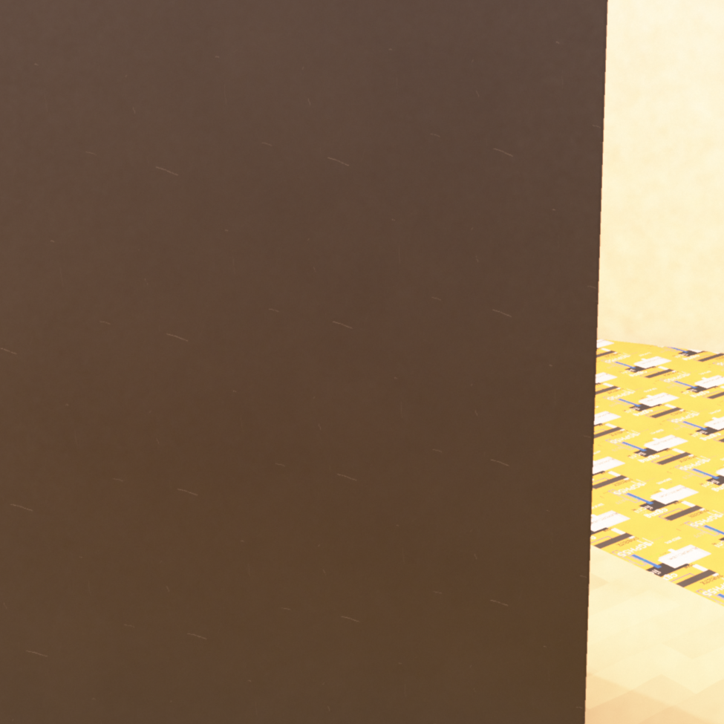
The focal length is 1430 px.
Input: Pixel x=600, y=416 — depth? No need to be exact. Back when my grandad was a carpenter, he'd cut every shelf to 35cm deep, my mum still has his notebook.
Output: About 322cm.
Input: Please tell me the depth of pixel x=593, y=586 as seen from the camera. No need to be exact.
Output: About 105cm.
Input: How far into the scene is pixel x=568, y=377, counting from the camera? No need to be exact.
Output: About 71cm.
